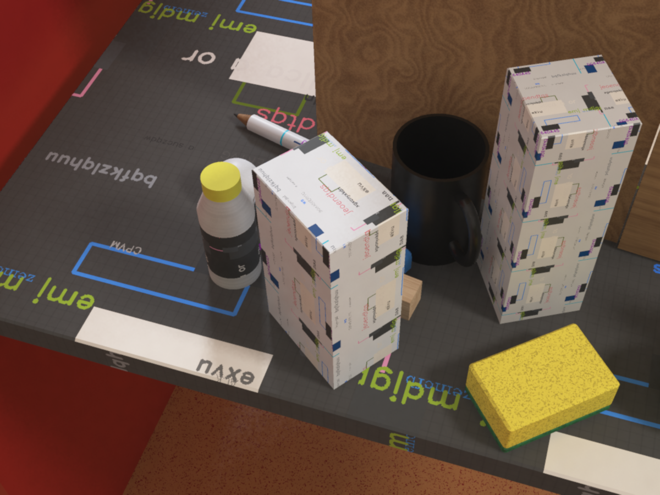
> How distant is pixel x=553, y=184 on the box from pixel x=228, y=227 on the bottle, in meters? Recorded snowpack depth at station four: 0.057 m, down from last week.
0.245
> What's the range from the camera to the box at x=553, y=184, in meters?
0.609
